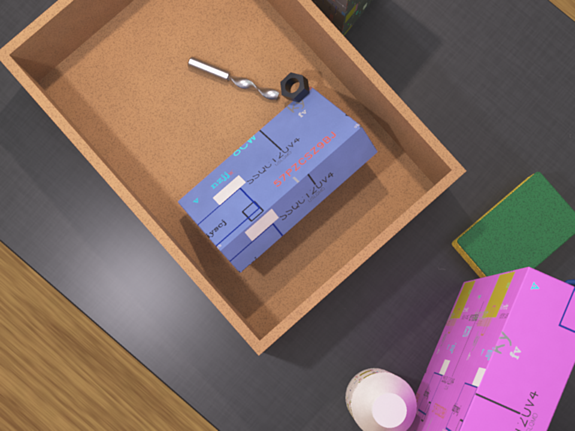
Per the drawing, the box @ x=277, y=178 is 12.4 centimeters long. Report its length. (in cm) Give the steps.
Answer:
Actual span: about 12.4 cm (your figure)
There's nothing to calculate: the length is 12.4 cm.
